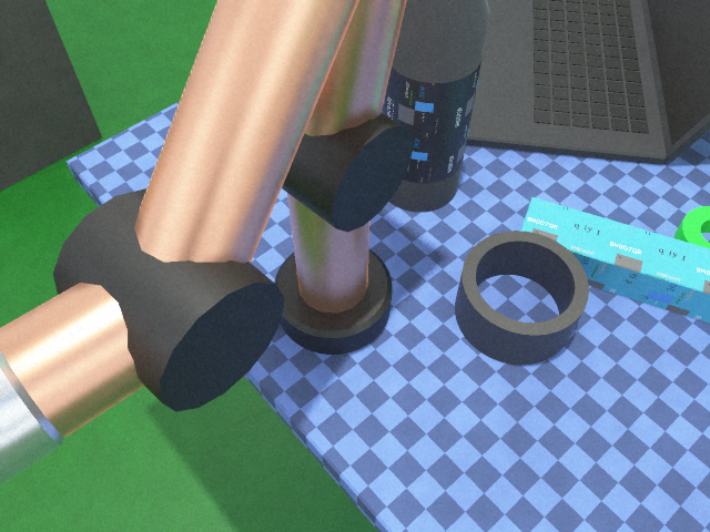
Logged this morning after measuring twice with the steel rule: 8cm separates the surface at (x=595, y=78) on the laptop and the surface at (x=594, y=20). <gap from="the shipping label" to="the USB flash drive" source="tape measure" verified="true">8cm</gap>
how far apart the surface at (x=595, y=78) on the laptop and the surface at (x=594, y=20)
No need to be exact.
8cm
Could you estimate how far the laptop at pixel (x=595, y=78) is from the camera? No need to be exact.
57cm
